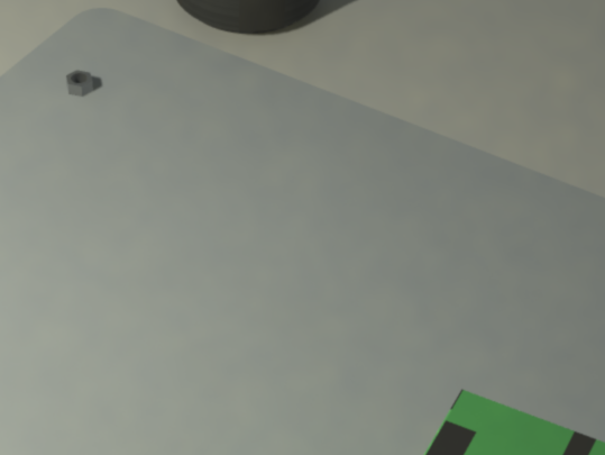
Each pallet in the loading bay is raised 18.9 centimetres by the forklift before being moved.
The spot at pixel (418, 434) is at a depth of 75.2 centimetres.
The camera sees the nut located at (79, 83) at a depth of 91.6 centimetres.
